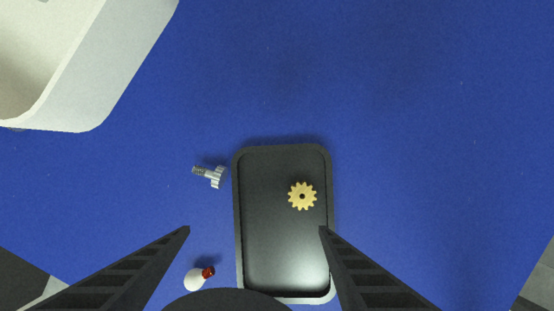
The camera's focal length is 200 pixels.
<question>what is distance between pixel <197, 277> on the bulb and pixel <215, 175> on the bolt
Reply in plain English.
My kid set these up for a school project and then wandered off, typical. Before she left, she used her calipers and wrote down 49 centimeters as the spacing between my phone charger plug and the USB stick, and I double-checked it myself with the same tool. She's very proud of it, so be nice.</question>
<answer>The direct distance between pixel <197, 277> on the bulb and pixel <215, 175> on the bolt works out to 13 centimeters.</answer>
